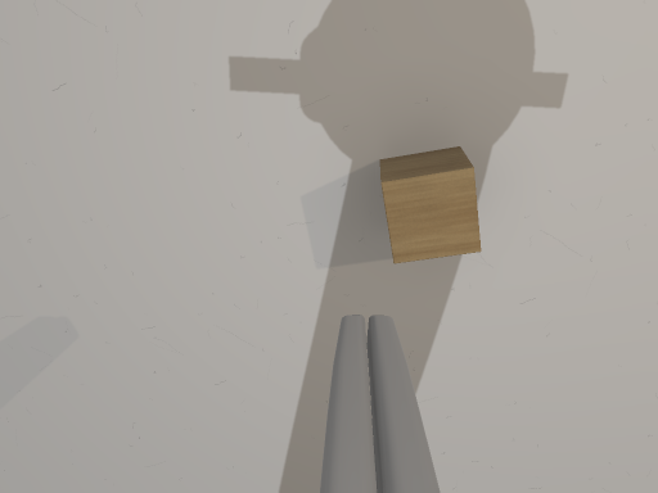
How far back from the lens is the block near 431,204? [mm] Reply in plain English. It's about 202mm away.
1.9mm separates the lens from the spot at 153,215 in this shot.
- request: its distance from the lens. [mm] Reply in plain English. I think there's been a mix-up: it looks like 250mm, not 1.9mm.
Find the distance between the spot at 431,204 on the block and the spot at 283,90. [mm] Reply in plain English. approx 79mm
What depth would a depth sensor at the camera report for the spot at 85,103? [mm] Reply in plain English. Its depth is about 231mm.
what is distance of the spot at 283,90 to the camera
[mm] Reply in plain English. Estimated at 222mm.
